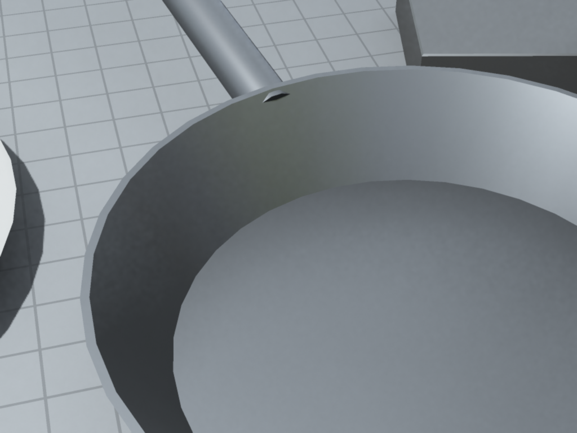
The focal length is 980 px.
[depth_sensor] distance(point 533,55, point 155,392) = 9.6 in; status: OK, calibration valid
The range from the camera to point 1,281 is 15 in.
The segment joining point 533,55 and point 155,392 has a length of 9.6 in.
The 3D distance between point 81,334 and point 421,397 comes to 4.9 in.
